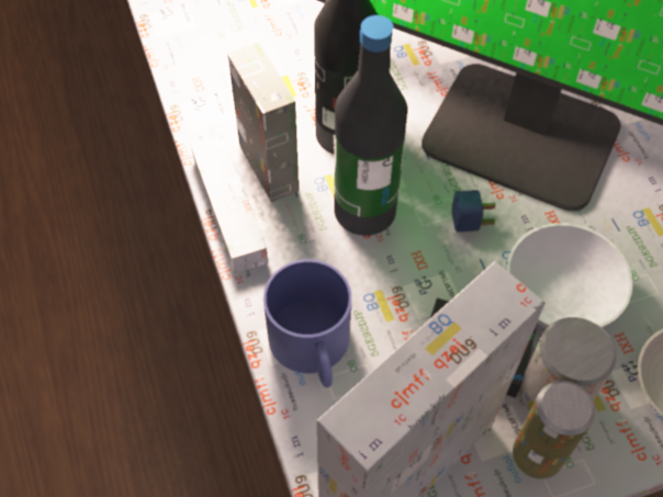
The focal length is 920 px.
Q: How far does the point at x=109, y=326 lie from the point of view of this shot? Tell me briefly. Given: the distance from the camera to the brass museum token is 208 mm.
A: The camera is 1855 mm from the point at x=109, y=326.
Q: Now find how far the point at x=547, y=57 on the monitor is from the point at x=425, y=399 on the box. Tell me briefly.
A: About 513 mm apart.
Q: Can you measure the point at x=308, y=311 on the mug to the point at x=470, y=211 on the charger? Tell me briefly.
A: It's about 218 mm.
